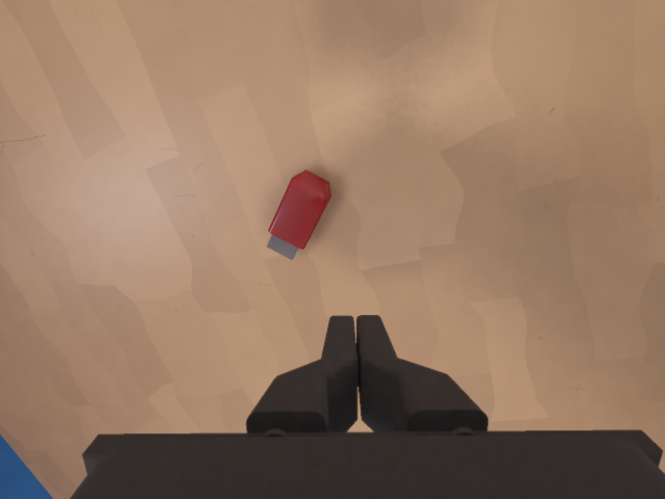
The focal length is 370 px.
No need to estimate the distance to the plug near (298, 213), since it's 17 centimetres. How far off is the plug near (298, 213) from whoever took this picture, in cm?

17

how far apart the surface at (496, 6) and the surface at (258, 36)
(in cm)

9.2

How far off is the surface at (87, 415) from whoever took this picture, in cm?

26.9

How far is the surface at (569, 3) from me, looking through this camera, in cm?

13.1

